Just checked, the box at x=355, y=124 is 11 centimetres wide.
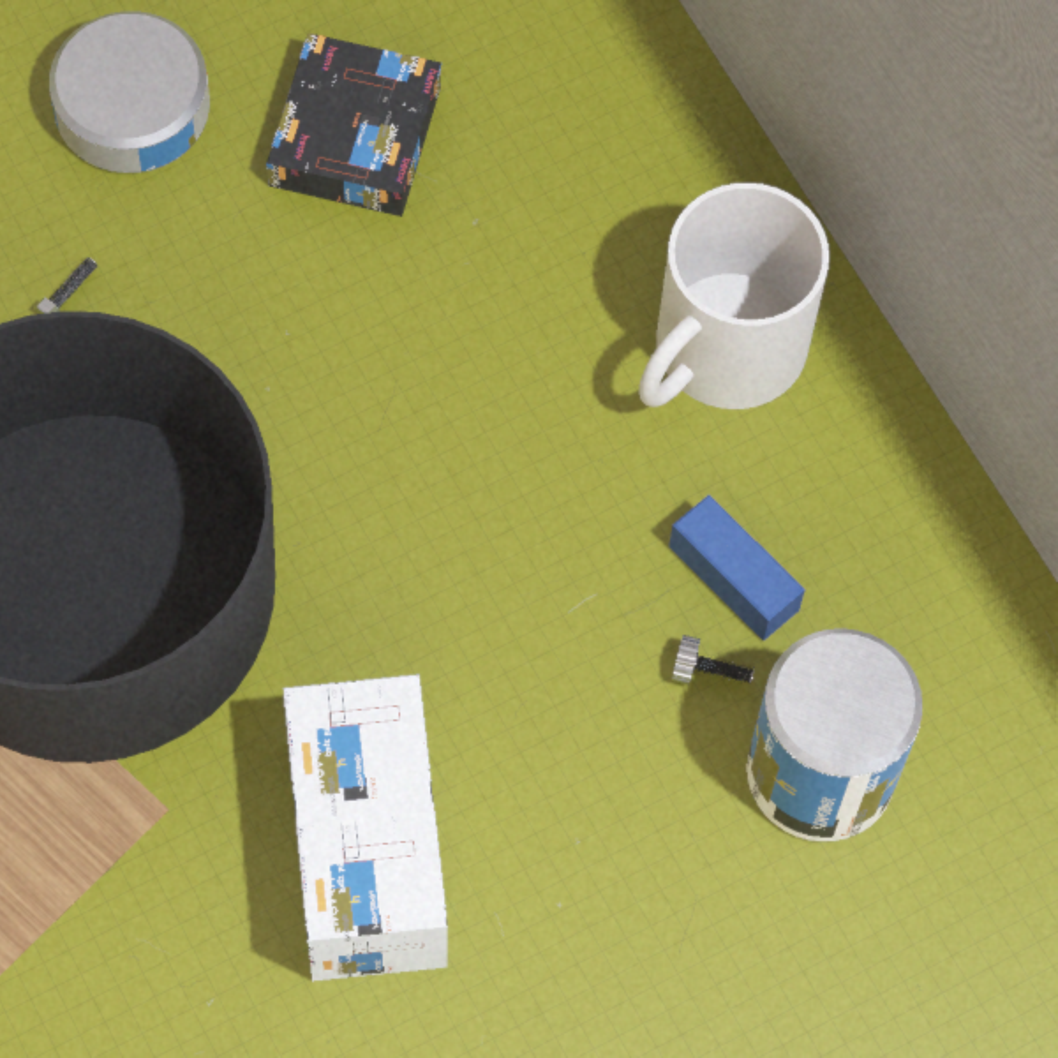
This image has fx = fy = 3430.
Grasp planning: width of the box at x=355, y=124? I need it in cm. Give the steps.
Actual size ≈ 11.0 cm (from the question)
There's nothing to calculate: the width is 11.0 cm.
